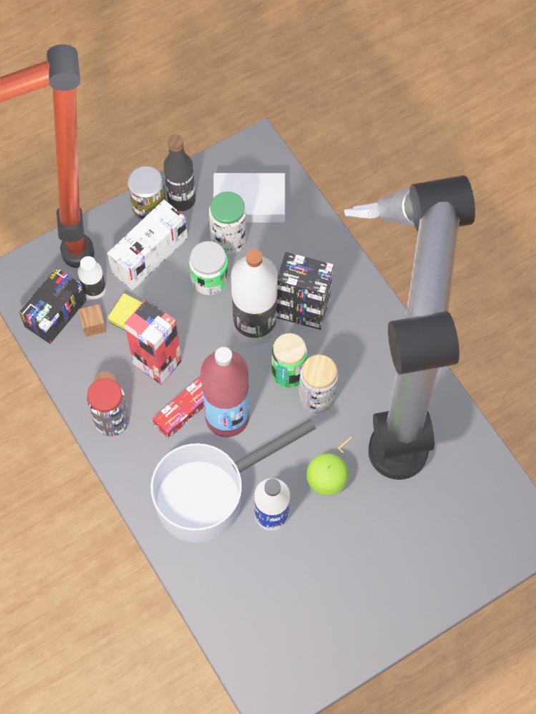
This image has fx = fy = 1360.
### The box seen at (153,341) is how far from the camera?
Looks like 2.54m.

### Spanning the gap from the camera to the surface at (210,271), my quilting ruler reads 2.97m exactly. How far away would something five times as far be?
That comes to 14.85m.

